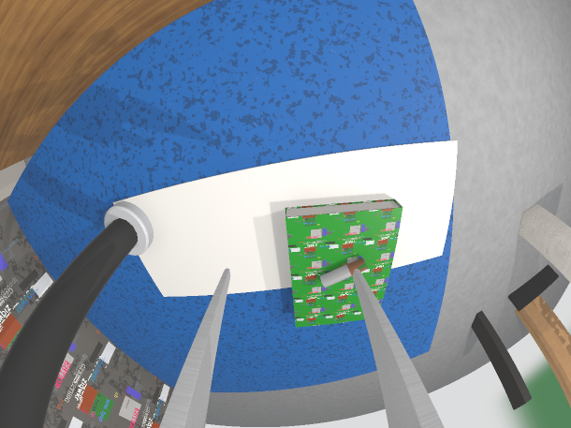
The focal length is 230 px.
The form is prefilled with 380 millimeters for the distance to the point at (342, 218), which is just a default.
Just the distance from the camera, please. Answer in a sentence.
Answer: The camera is 276 millimeters from the point at (342, 218).
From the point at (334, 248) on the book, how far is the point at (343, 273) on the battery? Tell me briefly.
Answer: 36 millimeters or so.
